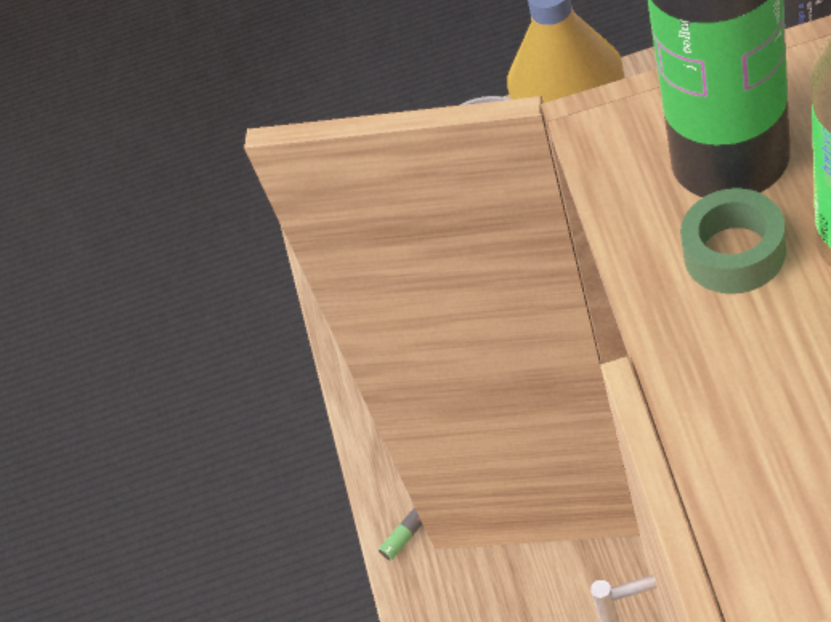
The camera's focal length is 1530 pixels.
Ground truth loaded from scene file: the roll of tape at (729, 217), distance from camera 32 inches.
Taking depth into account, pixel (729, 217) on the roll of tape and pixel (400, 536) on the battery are 24 inches apart.
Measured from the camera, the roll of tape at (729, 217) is 32 inches away.
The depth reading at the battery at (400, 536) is 53 inches.
